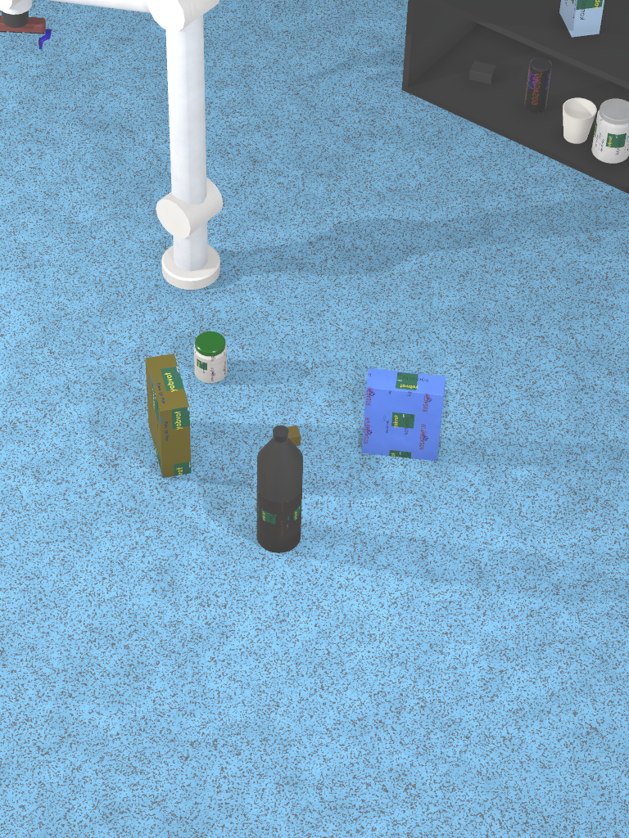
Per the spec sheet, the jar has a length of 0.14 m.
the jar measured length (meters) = 0.14
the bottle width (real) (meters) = 0.11
